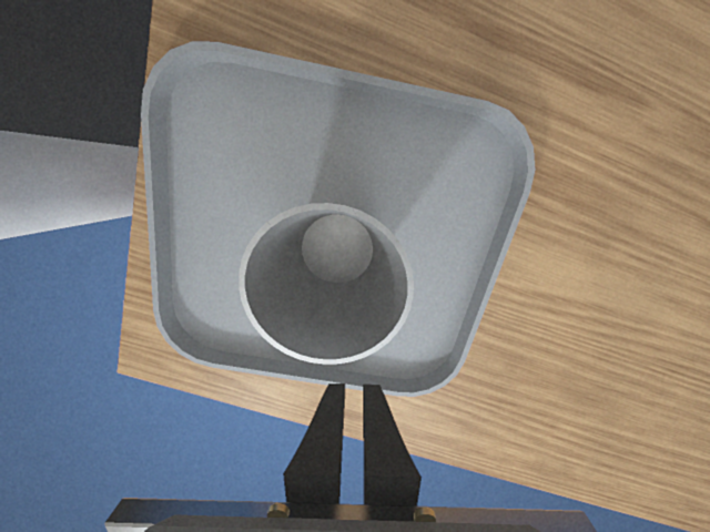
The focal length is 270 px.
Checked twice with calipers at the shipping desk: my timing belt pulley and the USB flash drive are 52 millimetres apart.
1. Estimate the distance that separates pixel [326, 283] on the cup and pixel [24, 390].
2090 millimetres
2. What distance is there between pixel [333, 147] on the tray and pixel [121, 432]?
2016 millimetres
